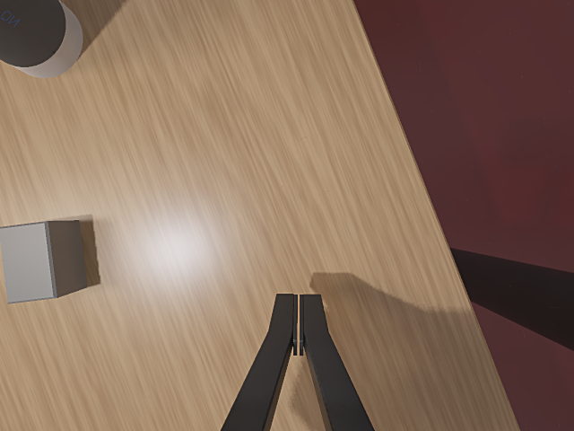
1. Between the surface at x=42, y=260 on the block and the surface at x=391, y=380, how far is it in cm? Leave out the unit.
22.3
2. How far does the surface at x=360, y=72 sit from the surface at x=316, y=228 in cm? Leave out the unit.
10.5
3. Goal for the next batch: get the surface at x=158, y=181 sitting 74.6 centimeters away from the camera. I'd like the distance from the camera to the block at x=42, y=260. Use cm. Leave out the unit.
17.3
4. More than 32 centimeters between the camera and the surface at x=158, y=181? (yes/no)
no
